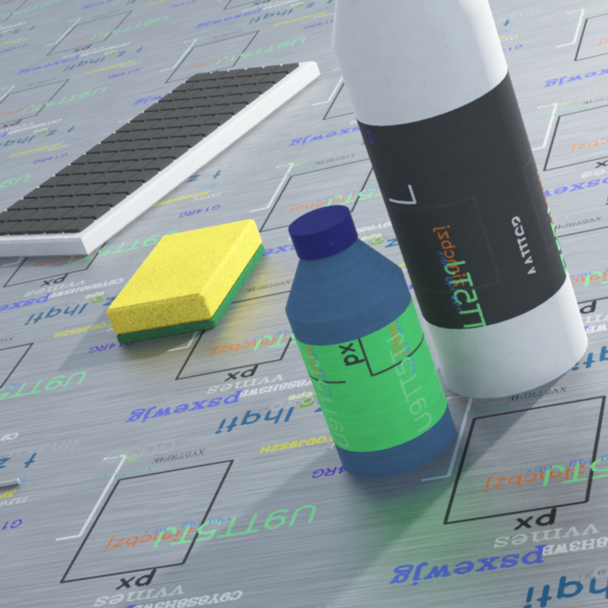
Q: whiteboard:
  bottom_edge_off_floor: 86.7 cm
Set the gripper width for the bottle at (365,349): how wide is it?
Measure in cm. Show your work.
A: Depth ≈ 86.5 cm
Edges: (303, 360), (419, 319)
Apparent size = √((419 - 303)² + (360 - 319)²) = 123 px
Focal length ≈ 1840 px
Actual size = depth · apparent size / focal length = 86.5 · 123 / 1840 = 5.8 cm
